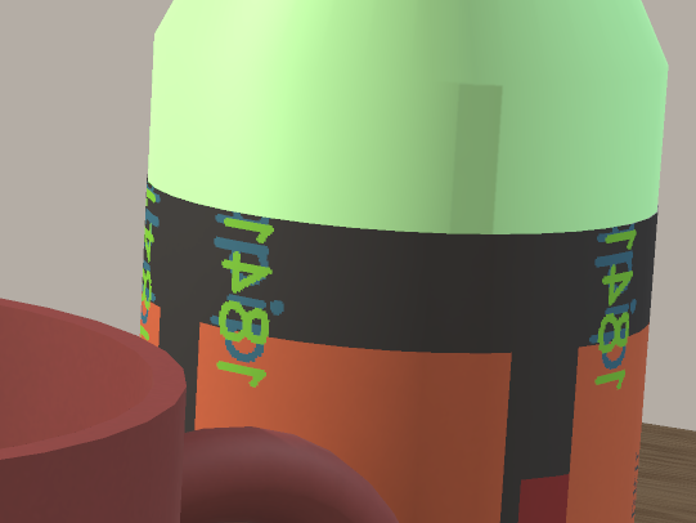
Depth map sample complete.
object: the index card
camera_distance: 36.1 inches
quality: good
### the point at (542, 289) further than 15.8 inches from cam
no

